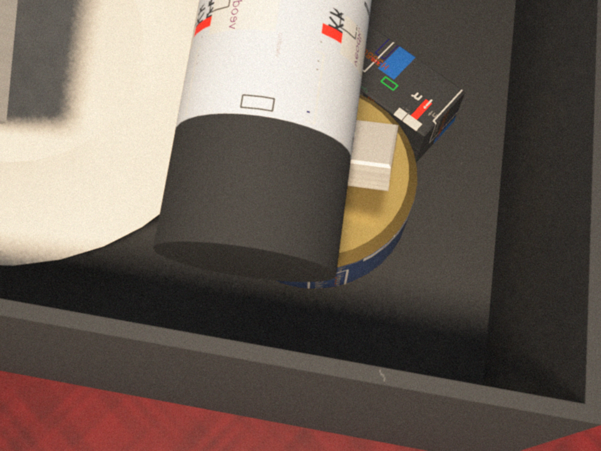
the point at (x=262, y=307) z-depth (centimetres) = 31
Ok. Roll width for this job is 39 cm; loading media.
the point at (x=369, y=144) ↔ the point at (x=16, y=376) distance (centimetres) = 17
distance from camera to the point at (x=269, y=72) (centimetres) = 22
